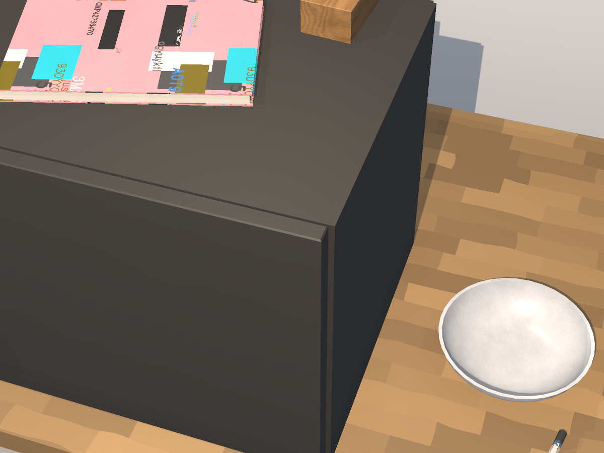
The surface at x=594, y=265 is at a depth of 102.2 cm.
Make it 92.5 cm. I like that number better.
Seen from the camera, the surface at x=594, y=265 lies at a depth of 102.2 cm.
